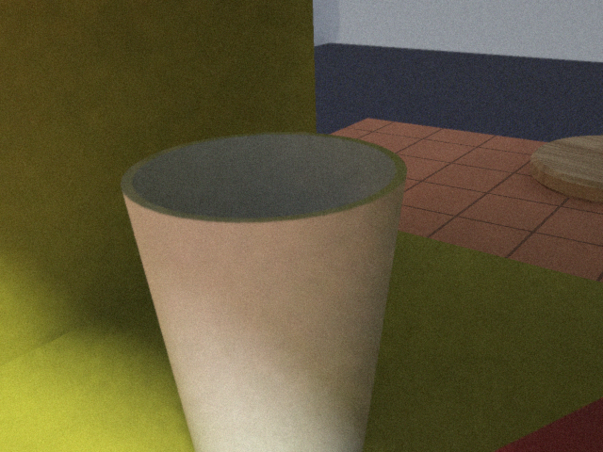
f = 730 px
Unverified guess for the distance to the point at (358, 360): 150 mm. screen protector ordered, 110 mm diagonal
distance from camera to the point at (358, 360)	203 mm
